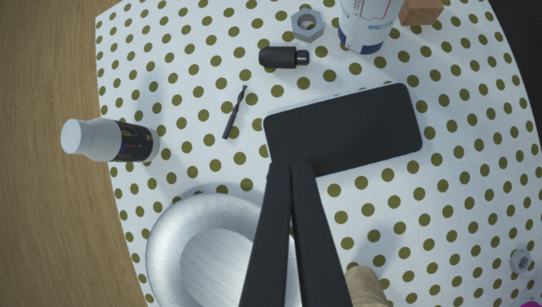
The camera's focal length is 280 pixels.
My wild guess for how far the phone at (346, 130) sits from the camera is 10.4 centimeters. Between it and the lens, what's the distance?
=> 26.9 centimeters
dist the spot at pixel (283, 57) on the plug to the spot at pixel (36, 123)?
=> 191.6 centimeters
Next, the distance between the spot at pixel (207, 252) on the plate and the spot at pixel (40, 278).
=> 202.9 centimeters
